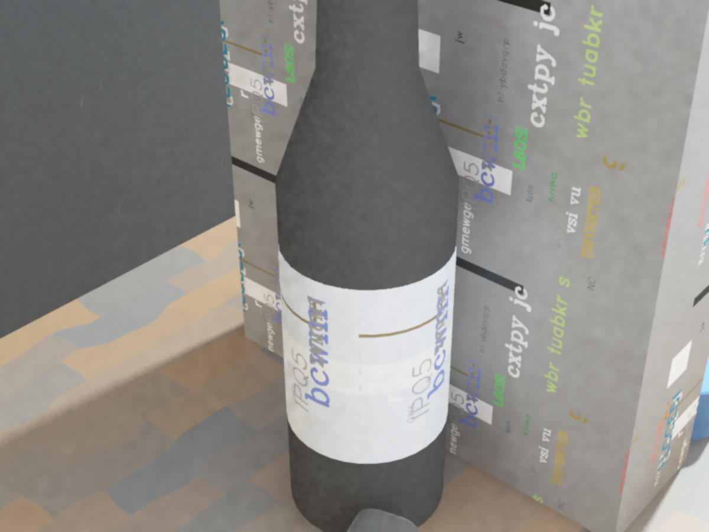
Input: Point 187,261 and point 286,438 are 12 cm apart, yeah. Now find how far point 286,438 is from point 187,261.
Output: No need to estimate: it's 12 cm.
